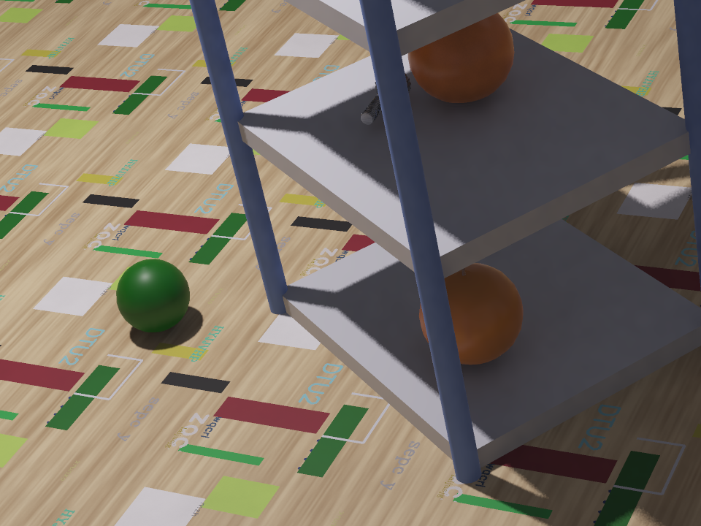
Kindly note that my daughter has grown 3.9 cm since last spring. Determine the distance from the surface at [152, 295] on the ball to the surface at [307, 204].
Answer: Roughly 20 cm.
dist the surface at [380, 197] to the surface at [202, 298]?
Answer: Roughly 30 cm.
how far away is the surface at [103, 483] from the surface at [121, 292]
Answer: Roughly 17 cm.
